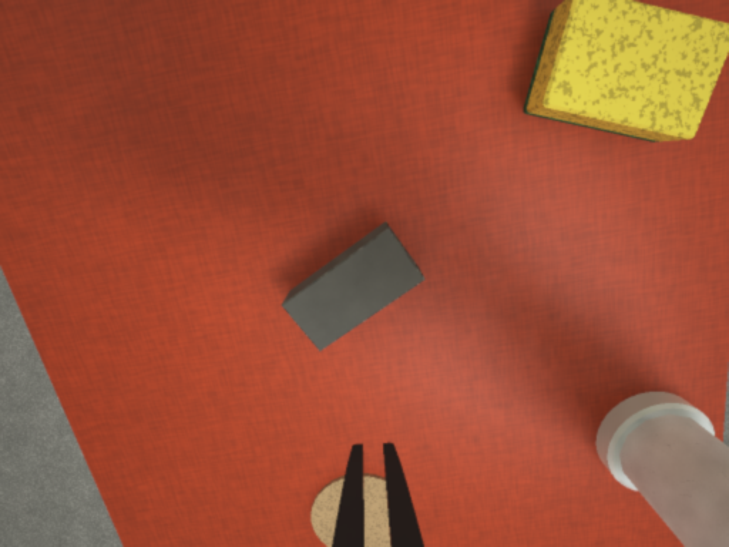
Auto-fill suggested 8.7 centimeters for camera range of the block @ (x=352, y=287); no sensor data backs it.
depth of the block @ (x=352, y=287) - 27.5 centimeters.
